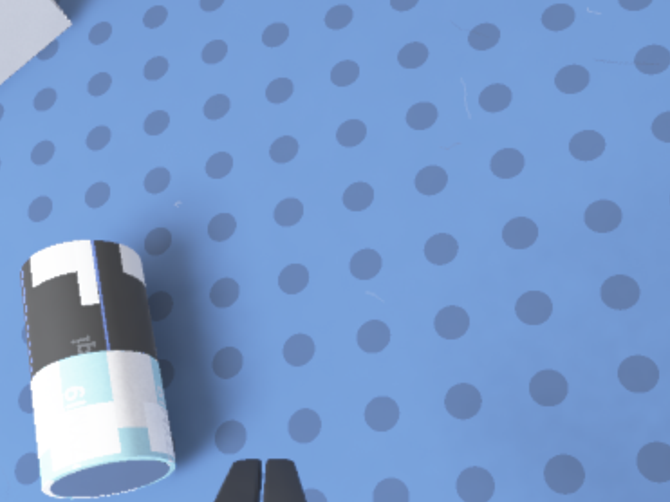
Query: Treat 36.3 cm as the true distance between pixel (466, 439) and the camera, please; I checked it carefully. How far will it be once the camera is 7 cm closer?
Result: 29.3 cm
